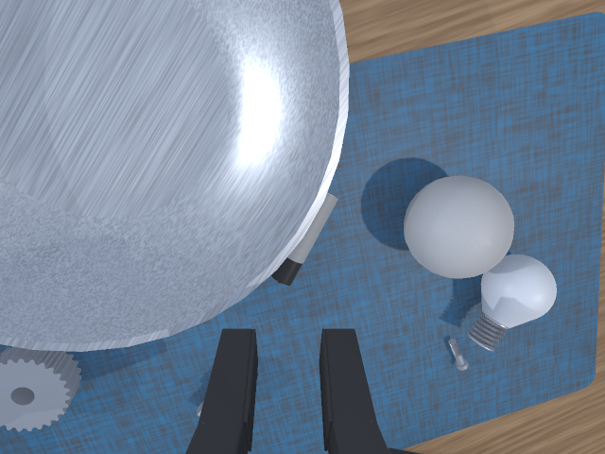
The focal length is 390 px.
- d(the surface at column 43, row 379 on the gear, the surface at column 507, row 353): 226 mm
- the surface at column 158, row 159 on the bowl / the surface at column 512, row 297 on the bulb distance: 161 mm
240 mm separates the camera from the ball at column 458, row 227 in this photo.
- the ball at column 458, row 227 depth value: 240 mm
